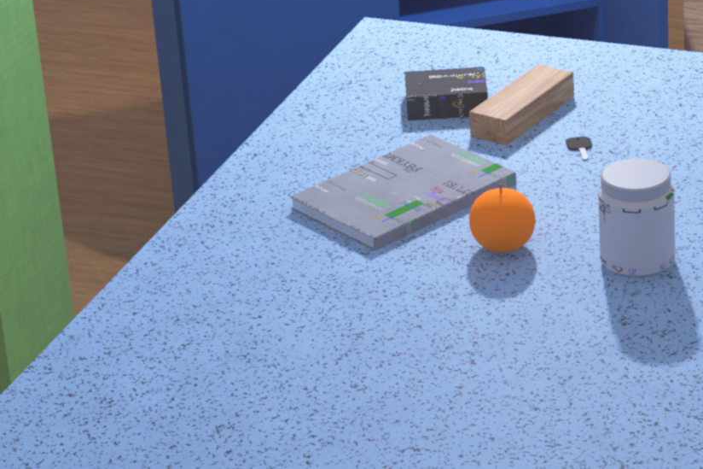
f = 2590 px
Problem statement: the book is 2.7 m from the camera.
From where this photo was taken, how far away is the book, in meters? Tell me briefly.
It's 2.7 m away.
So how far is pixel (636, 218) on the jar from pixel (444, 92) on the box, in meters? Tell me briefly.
I get 0.44 m.
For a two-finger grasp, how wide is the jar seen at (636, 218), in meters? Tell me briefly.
0.07 m
